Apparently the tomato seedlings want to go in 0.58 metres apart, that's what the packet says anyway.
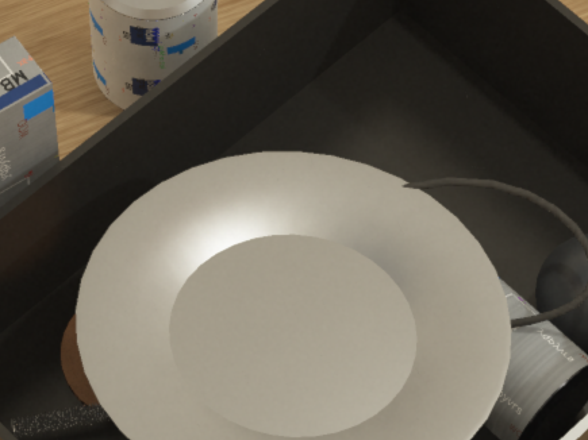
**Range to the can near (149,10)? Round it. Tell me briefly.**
Around 1.4 metres.

